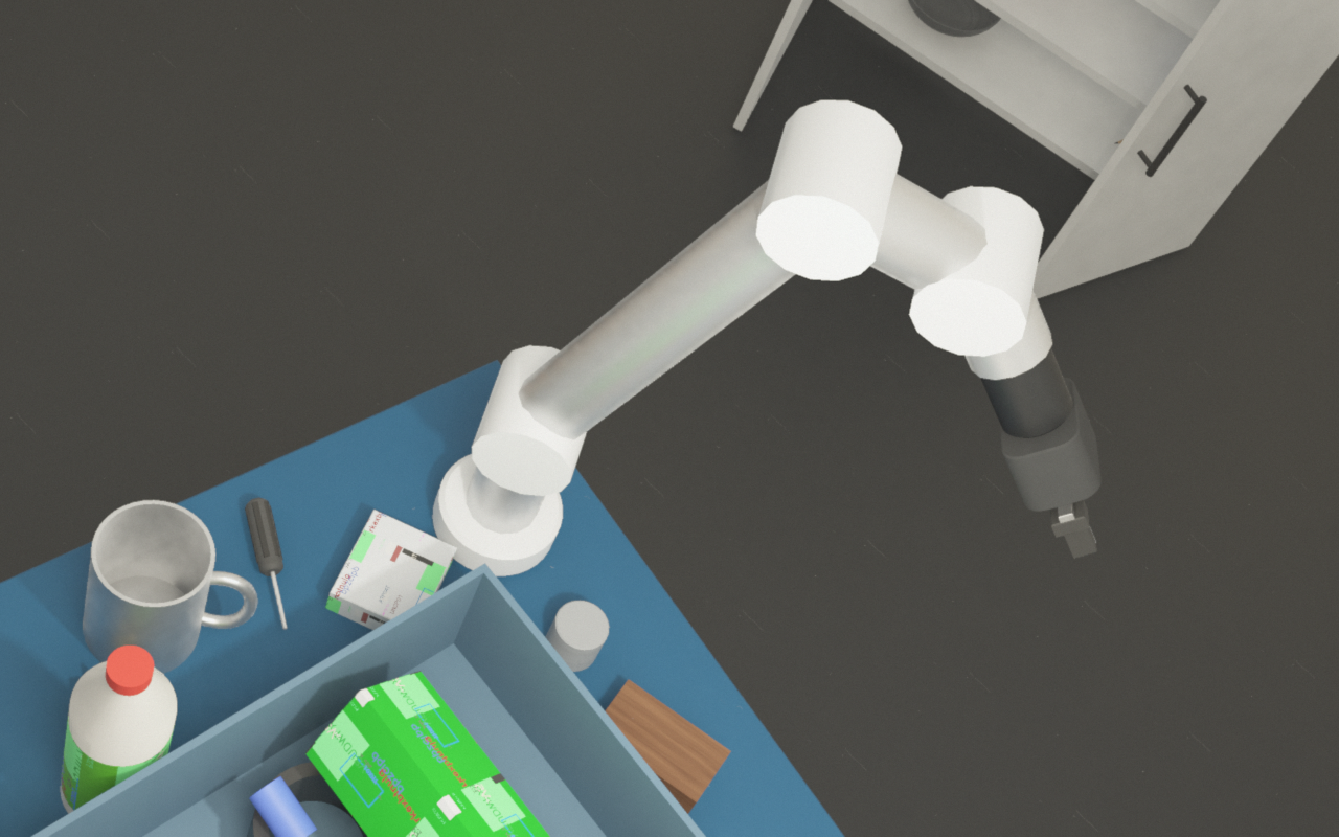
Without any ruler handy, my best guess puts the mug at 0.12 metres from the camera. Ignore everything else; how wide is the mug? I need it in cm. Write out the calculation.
Depth ≈ 158.7 cm
Edges: (82, 630), (214, 544)
Apparent span = √((214 − 82)² + (630 − 544)²) = 158 px
Focal length ≈ 2190 px
Actual span = depth × apparent span / focal length = 158.7 × 158 / 2190 = 11.4 cm
